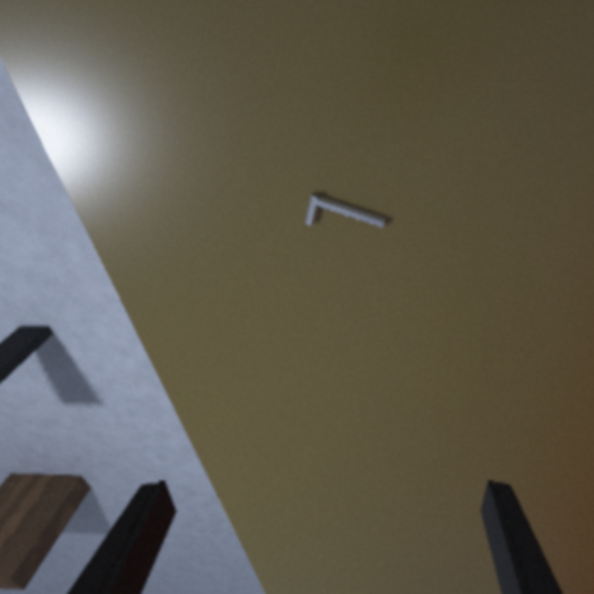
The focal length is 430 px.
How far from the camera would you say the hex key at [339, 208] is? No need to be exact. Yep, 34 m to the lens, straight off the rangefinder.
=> Roughly 34 centimeters. The 34 m figure must have the wrong number or unit.
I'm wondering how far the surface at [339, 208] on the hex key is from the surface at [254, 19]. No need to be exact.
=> 12 centimeters
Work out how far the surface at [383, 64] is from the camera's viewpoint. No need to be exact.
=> 29 centimeters
